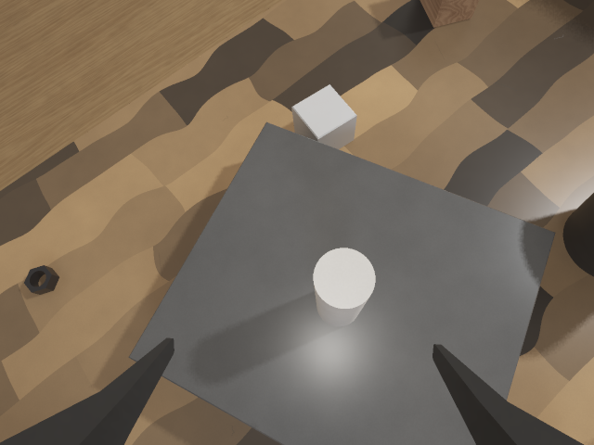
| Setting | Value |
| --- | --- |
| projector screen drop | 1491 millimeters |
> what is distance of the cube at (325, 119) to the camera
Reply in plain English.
The camera is 308 millimeters from the cube at (325, 119).
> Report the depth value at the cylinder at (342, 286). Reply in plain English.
173 millimeters from the camera.
